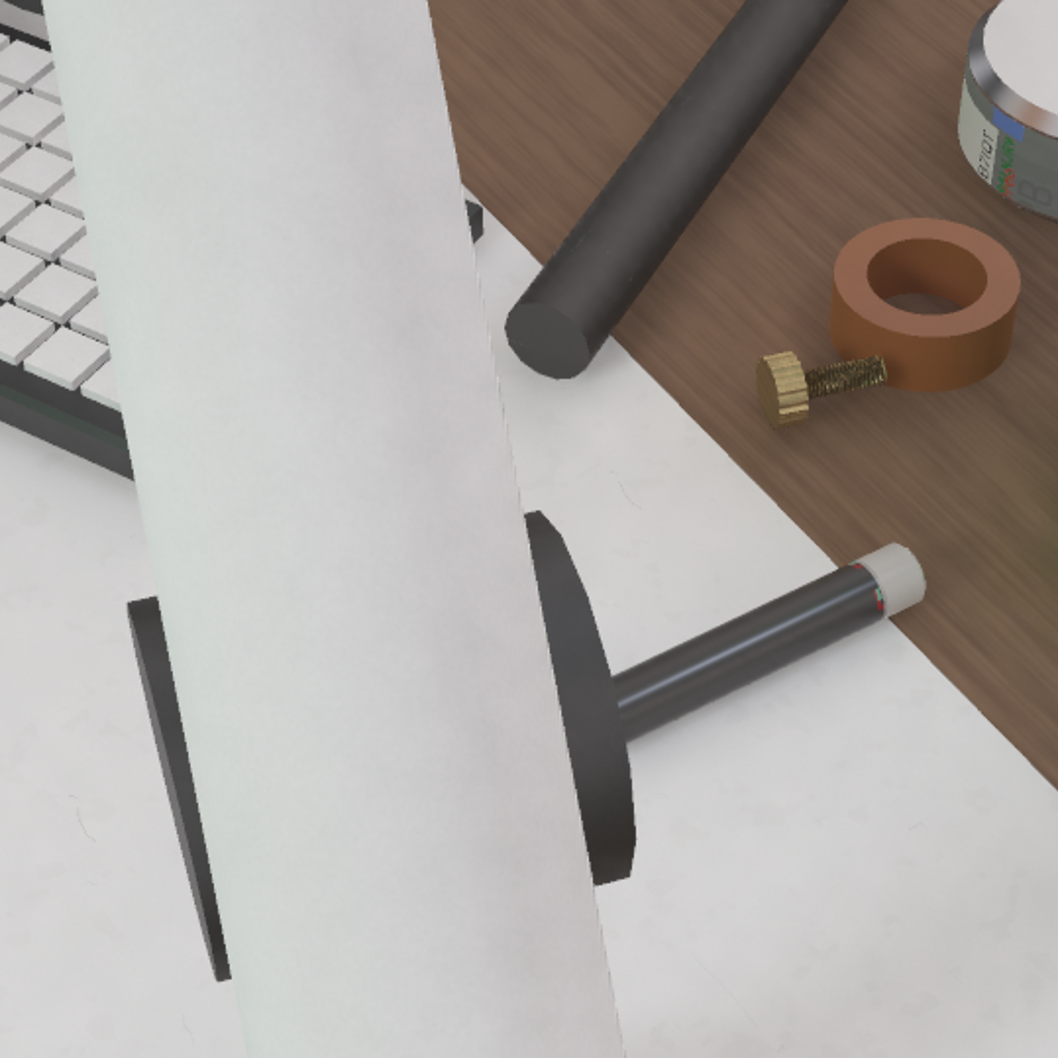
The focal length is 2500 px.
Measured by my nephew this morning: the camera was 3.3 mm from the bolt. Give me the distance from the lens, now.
That 3.3 mm doesn't fit this picture. I'd estimate 639 mm.
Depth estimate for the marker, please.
584 mm
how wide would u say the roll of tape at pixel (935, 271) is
48 mm
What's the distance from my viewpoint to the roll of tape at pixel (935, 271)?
681 mm
